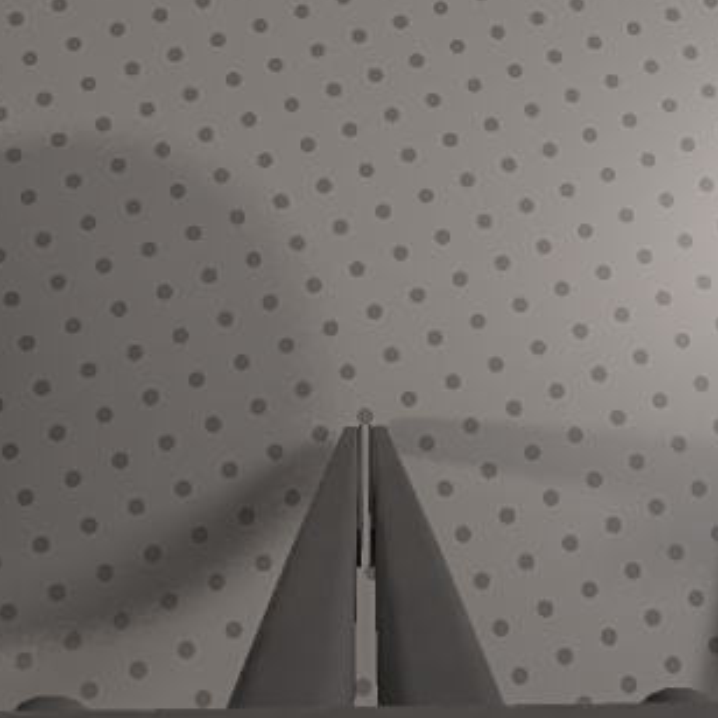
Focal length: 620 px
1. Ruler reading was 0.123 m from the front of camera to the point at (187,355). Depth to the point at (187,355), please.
0.123 m.
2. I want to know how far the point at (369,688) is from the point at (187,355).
About 0.073 m.
